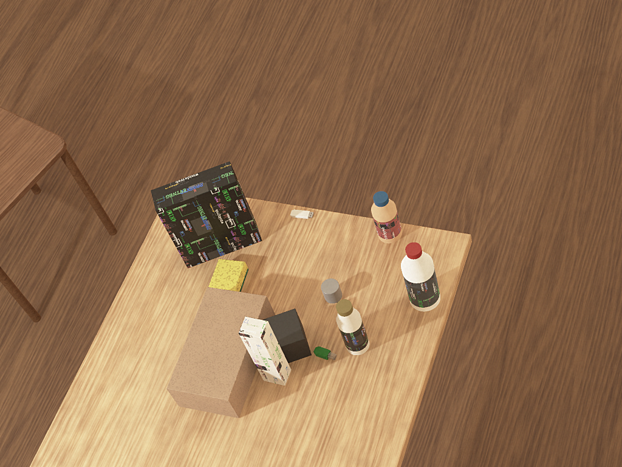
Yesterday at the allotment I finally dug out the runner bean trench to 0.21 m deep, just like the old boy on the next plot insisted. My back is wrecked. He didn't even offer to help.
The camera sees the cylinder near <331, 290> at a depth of 2.1 m.
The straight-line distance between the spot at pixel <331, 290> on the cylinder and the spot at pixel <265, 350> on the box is 0.23 m.
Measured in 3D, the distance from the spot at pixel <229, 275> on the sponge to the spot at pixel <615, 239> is 1.39 m.
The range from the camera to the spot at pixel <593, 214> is 3.15 m.
